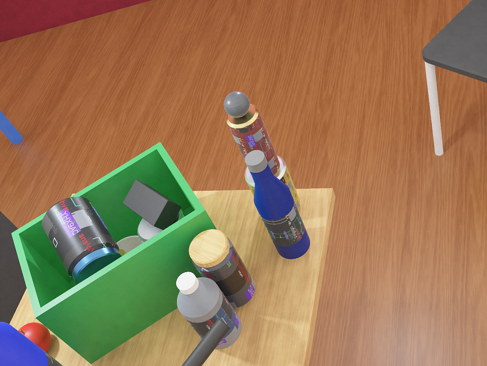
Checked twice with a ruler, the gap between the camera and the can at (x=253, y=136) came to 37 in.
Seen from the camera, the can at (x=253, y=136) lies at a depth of 37 in.
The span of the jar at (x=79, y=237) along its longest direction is 5 in.
